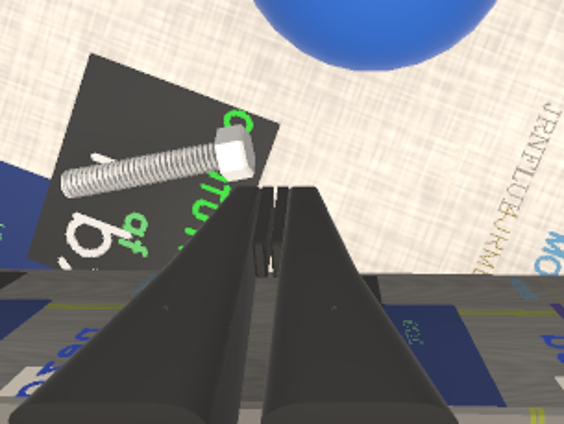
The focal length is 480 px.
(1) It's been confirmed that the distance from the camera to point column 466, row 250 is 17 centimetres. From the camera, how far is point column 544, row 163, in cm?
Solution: 15.8 centimetres.
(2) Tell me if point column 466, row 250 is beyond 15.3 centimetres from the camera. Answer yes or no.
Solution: Yes.
